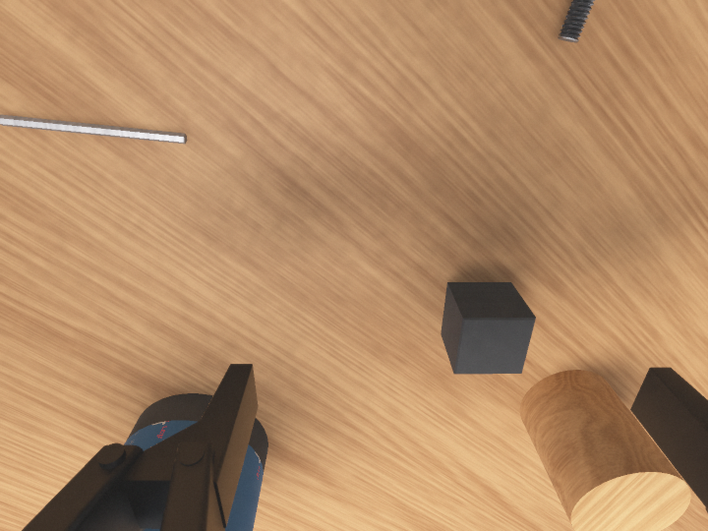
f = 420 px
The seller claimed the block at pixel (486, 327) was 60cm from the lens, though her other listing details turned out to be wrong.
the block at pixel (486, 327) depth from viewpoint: 14cm
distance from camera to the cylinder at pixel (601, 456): 15cm
